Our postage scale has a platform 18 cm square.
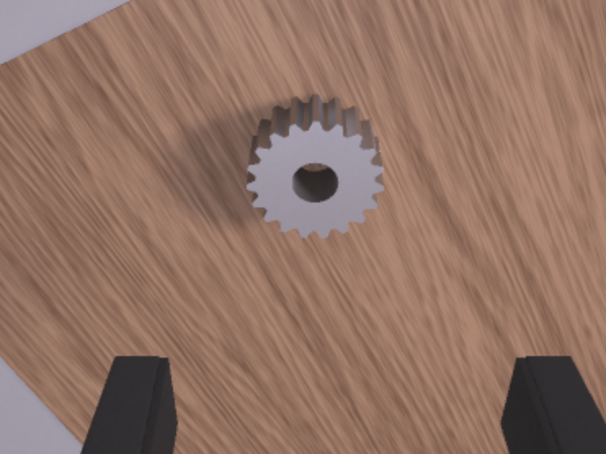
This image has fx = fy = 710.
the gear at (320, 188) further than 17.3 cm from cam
Yes.
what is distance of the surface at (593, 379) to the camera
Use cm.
Approximately 28.2 cm.
